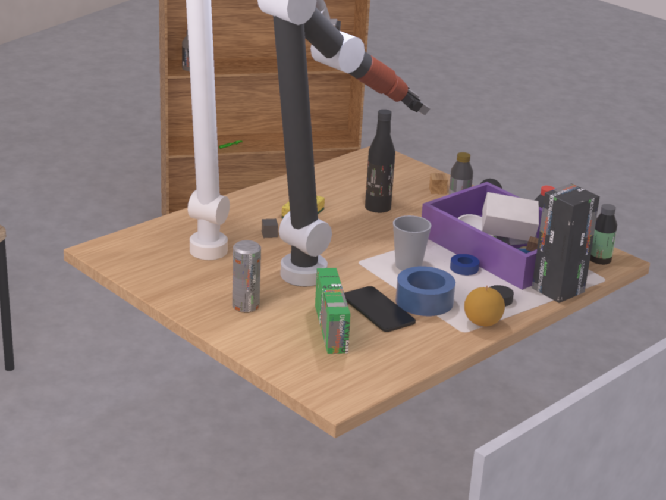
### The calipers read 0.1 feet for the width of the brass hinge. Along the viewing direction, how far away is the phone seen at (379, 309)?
Roughly 8.3 feet

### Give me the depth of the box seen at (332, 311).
Roughly 7.8 feet

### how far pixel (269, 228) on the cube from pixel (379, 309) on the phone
Roughly 1.2 feet

